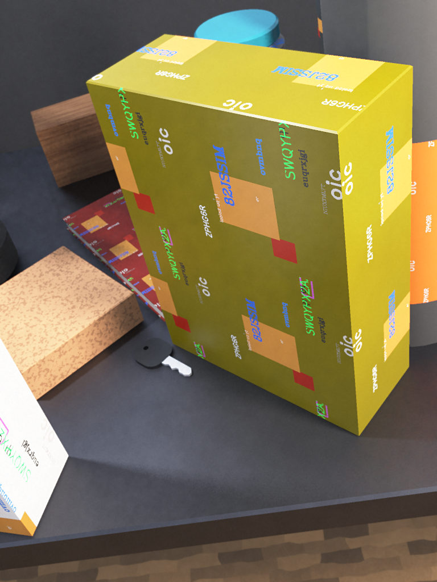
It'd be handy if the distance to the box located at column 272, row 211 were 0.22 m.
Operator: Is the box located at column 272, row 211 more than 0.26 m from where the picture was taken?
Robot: Yep
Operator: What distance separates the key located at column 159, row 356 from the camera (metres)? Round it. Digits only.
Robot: 0.47
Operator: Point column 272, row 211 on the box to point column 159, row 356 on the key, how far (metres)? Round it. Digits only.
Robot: 0.19
